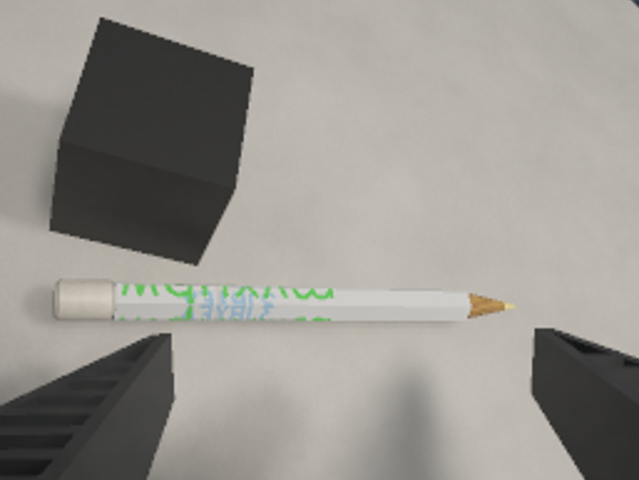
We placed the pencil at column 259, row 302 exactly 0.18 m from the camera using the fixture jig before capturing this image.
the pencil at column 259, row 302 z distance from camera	0.18 m
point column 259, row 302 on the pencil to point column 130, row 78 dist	0.063 m
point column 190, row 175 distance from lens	0.155 m
